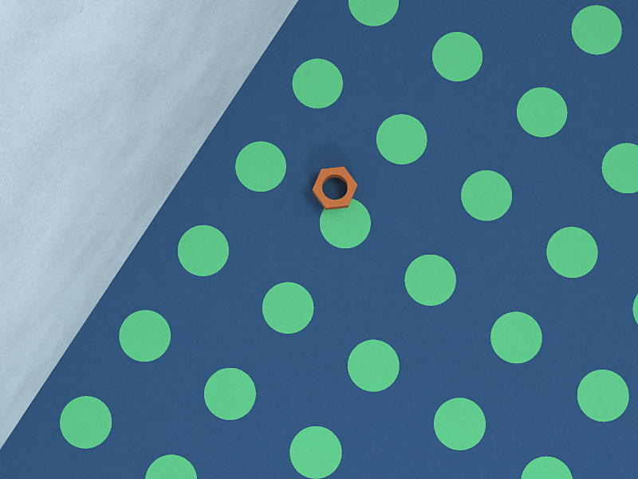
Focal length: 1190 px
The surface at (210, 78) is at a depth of 0.347 meters.
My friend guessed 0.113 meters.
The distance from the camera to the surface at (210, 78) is 0.347 meters.
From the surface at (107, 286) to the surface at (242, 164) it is 0.06 meters.
